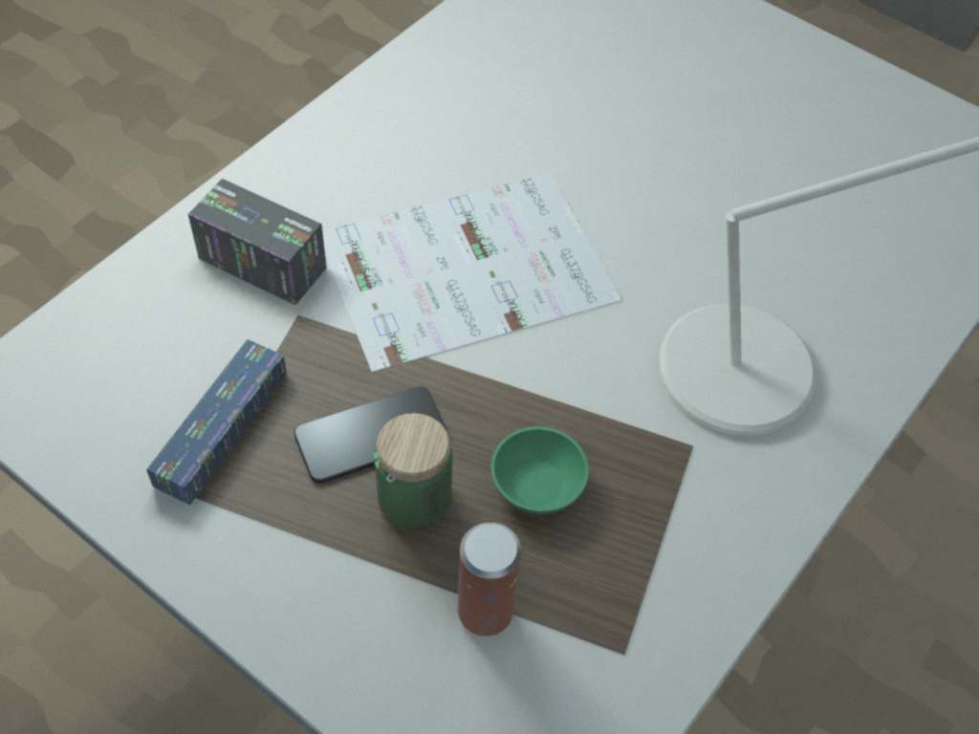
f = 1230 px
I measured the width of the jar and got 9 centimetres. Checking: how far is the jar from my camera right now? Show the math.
Physical size ≈ 9.0 cm (from the question)
Edges: (376, 471), (451, 471)
Size in pixels = 451 - 376 = 75 px
Depth = focal length · physical size / size in pixels = 1230 · 9.0 / 75 = 147.6 cm
